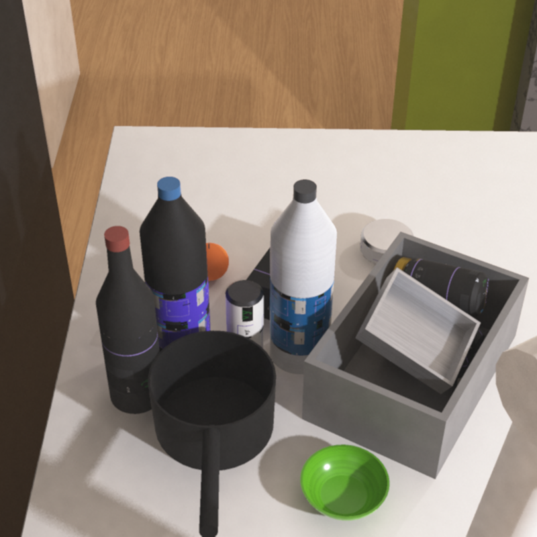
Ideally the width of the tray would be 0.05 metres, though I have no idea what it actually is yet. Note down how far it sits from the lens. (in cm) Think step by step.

Physical size: about 14.6 cm
Opposite edges: (374, 301), (463, 360)
Size in pixels = sqrt((463 - 374)^2 + (360 - 301)^2) = 107 px
Focal length: about 1040 px
Distance = focal length * physical size / size in pixels = 1040 * 14.6 / 107 = 141.9 cm
